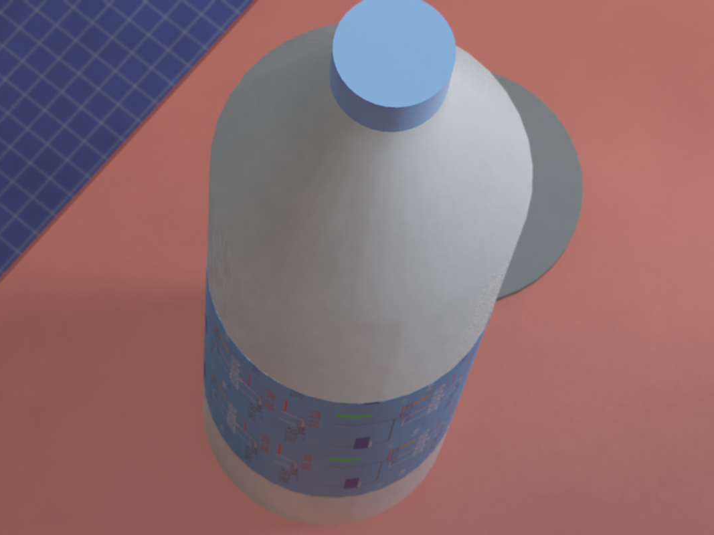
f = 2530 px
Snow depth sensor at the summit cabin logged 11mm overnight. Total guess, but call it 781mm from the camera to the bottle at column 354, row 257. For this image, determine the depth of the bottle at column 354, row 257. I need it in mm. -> about 658mm
